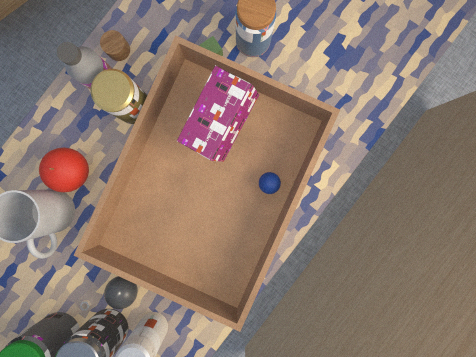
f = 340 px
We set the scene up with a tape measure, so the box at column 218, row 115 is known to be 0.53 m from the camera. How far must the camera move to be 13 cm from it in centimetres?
40 cm.
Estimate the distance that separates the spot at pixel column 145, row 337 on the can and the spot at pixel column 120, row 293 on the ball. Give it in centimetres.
9.5 cm.
